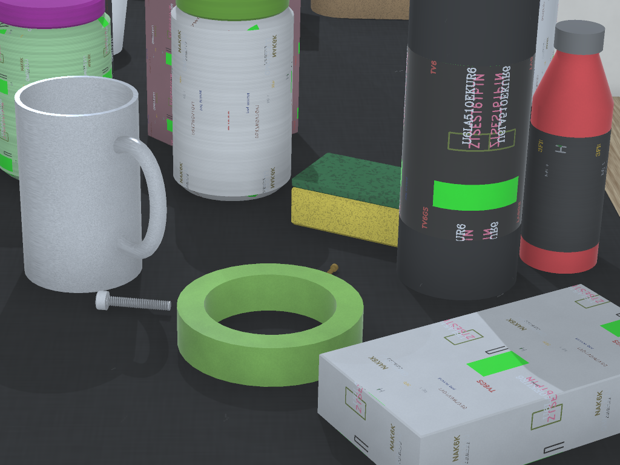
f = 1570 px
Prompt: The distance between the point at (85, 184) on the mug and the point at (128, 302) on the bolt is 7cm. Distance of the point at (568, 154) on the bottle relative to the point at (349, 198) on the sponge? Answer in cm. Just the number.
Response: 14.1

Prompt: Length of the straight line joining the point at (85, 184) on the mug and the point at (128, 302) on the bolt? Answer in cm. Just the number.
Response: 7

